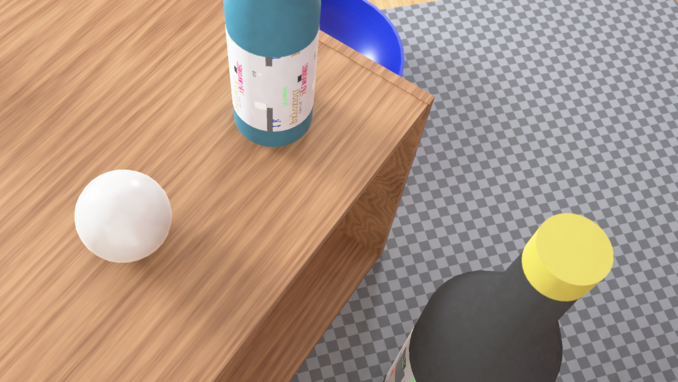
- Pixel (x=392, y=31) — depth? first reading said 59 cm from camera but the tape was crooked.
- 63.7 cm
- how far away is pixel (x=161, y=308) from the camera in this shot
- 31.8 cm
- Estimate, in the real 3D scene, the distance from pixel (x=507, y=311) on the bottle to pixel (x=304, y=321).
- 26.9 cm
